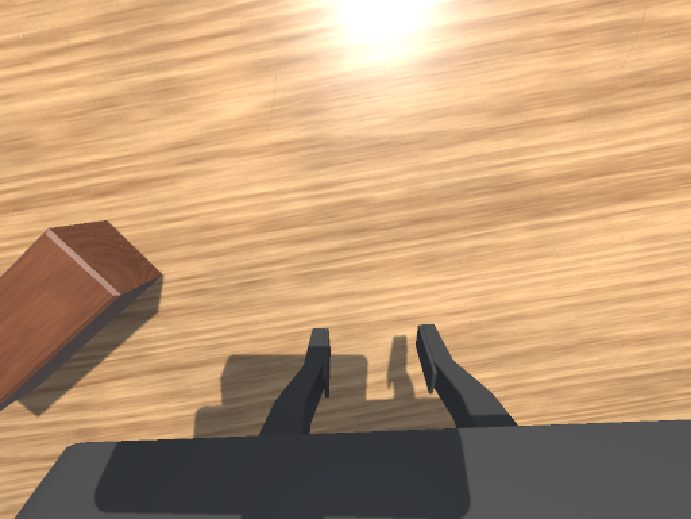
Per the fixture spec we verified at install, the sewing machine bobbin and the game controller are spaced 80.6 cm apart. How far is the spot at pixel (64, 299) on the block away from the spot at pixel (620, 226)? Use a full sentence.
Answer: Between the spot at pixel (64, 299) on the block and the spot at pixel (620, 226), the distance is 25.1 cm.
